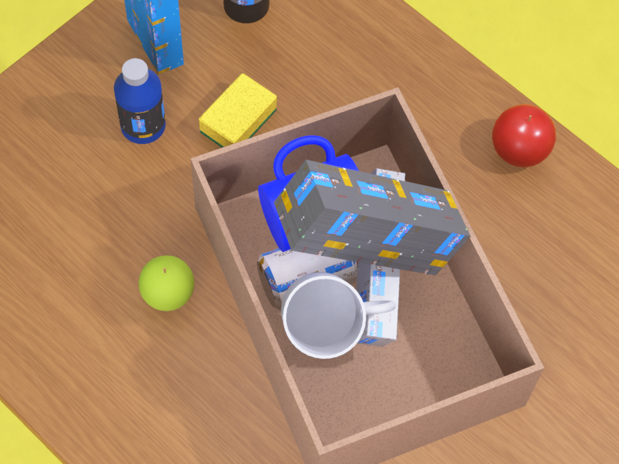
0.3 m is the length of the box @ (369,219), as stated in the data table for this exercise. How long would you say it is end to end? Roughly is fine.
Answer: The answer is 0.3 m.
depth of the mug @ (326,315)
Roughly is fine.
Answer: 2.2 m from the camera.
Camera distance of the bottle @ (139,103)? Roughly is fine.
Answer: 2.3 m.
